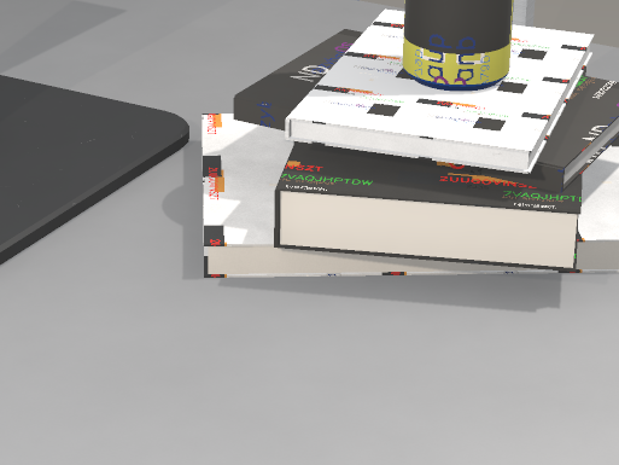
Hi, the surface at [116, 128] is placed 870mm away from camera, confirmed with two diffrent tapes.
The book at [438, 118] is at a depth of 746mm.
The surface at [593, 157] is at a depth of 763mm.
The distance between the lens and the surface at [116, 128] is 870mm.
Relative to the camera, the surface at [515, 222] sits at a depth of 724mm.
